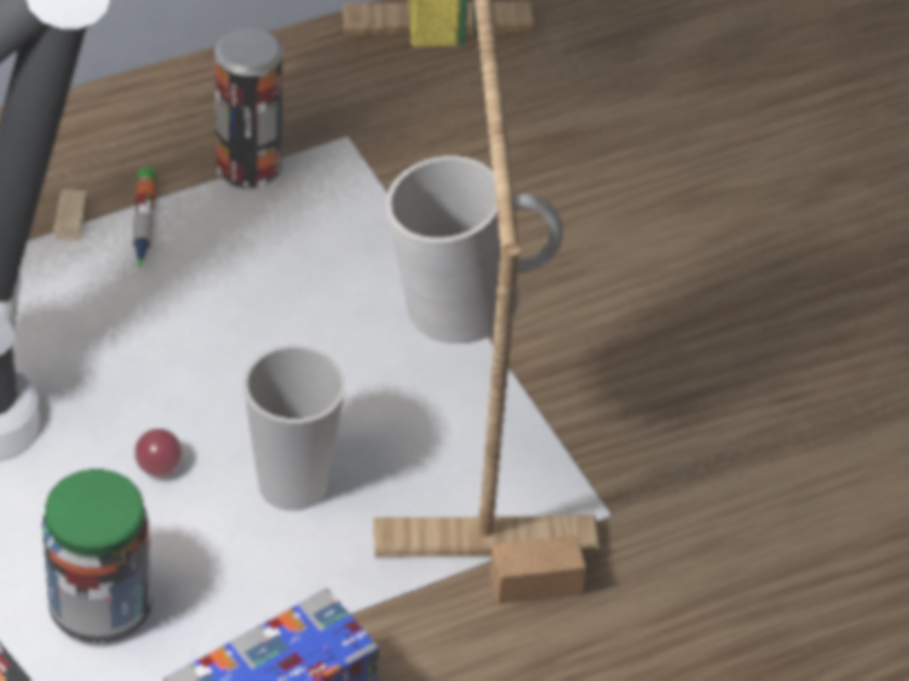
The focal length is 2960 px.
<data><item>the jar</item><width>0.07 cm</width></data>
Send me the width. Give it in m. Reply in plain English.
I think there's been a mix-up: it looks like 0.07 m, not 0.07 cm.
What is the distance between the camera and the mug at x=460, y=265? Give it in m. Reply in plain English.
Close to 1.96 m.
